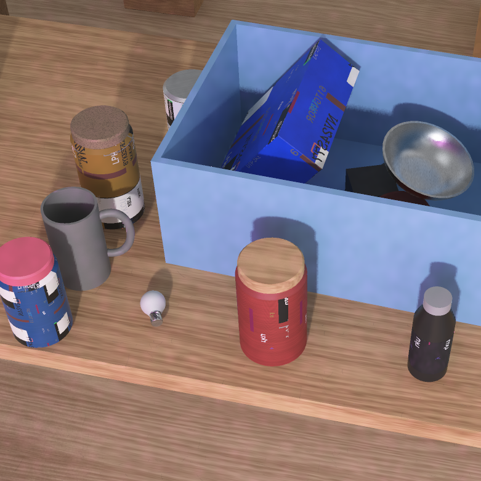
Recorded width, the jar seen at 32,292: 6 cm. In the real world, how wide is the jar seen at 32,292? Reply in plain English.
The width of the jar seen at 32,292 is 6 cm.

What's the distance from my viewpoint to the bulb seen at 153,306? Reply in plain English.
In camera coordinates, the bulb seen at 153,306 has a depth of 100 cm.

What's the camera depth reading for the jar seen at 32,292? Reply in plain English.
The range from the camera to the jar seen at 32,292 is 92 cm.

